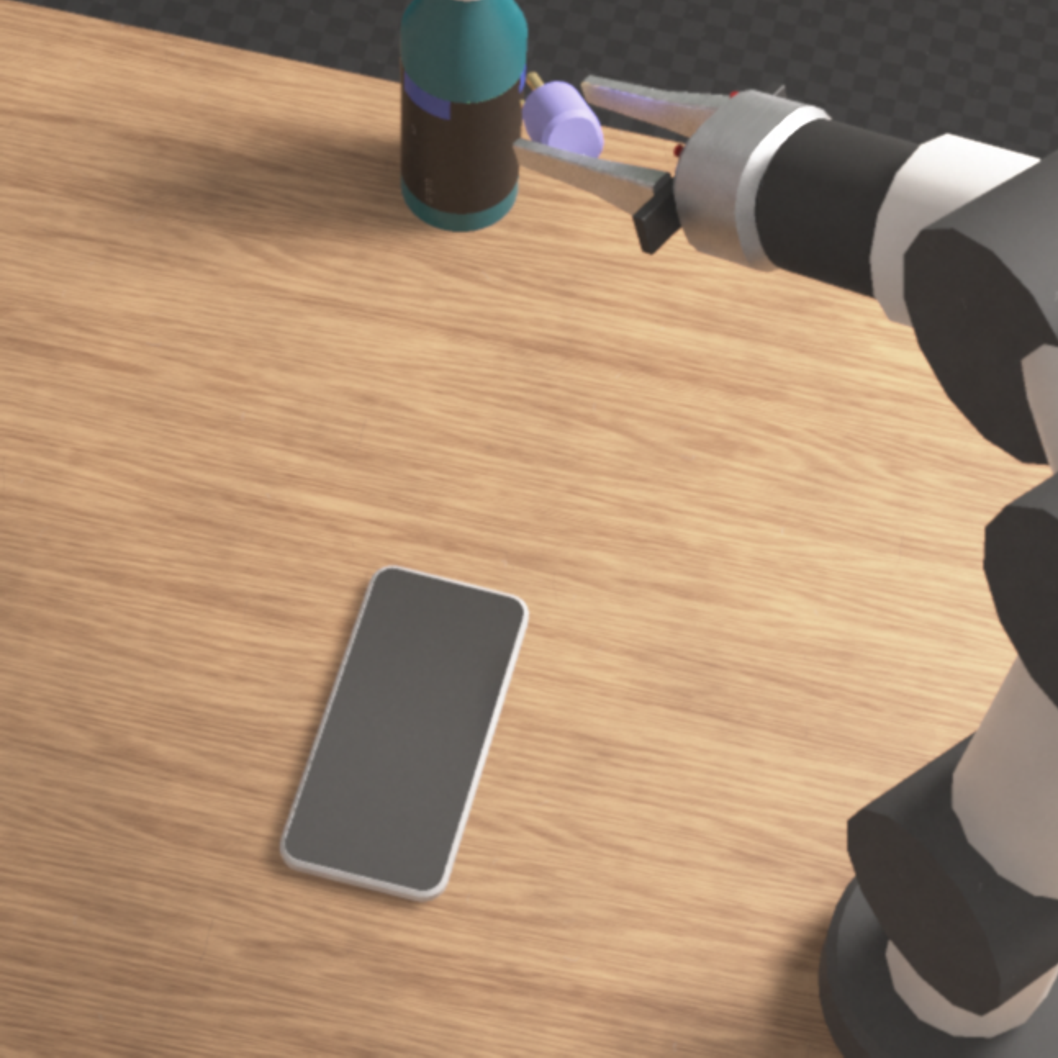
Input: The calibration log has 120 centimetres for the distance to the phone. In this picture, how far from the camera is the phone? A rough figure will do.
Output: 120 centimetres
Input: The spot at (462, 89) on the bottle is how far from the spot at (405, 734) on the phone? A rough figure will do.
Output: 28 centimetres
